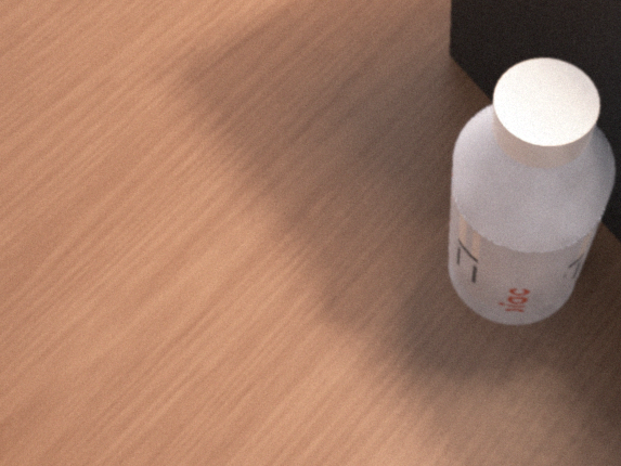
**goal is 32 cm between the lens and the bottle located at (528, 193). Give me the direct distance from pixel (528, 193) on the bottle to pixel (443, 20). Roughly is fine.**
Somewhere around 17 cm.

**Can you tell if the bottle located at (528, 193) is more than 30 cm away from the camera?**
no

